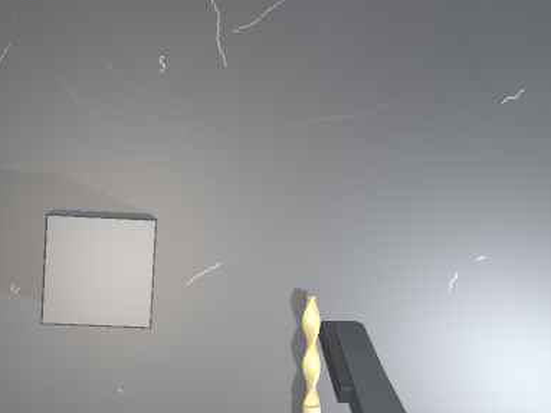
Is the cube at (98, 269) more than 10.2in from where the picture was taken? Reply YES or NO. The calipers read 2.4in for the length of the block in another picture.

NO

